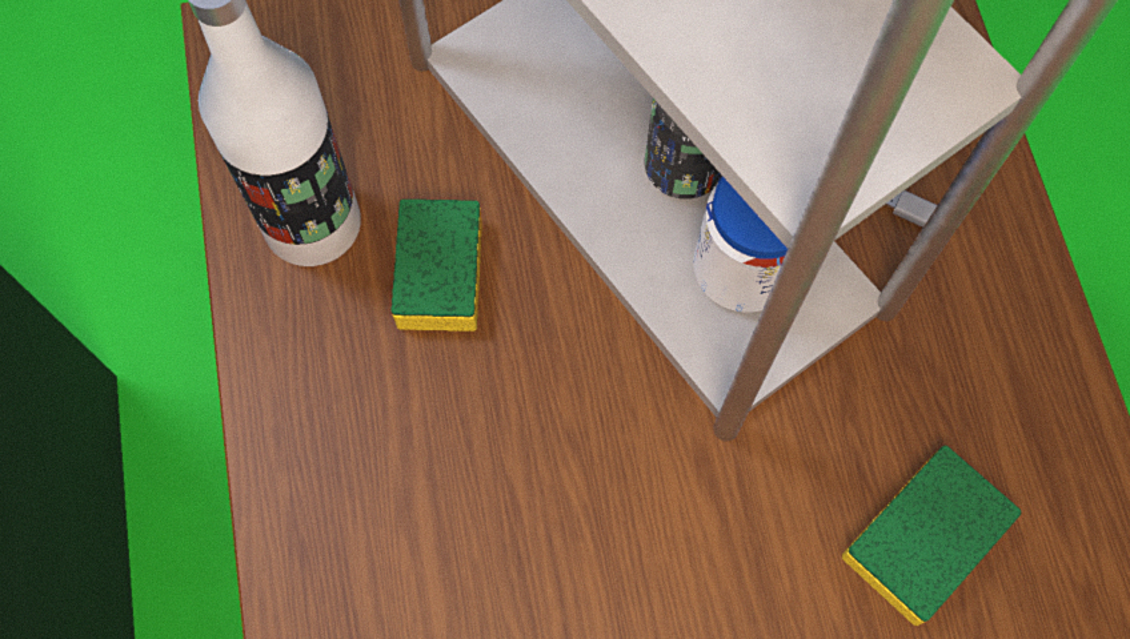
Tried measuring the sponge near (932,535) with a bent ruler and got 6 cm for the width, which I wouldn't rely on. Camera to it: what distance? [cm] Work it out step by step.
Physical size ≈ 6.9 cm
Opposite edges: (893, 499), (971, 570)
Apparent size = √((971 - 893)² + (570 - 499)²) = 105 px
Focal length ≈ 1250 px
Depth = focal length · physical size / apparent size = 1250 · 6.9 / 105 = 82.1 cm
